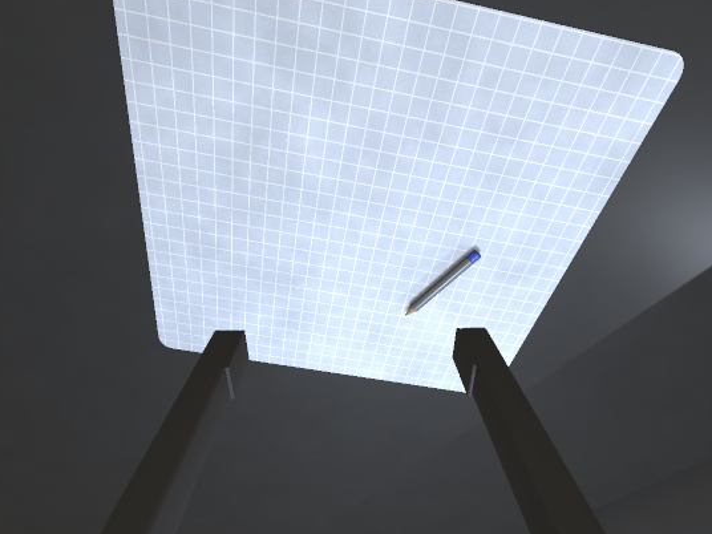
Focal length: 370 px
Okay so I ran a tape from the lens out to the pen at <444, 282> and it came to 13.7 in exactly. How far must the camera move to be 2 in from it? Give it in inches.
11.7 in
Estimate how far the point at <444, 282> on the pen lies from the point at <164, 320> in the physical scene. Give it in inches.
about 11.7 in
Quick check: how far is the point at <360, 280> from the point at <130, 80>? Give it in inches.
about 9.6 in
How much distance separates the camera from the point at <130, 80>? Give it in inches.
about 10.7 in
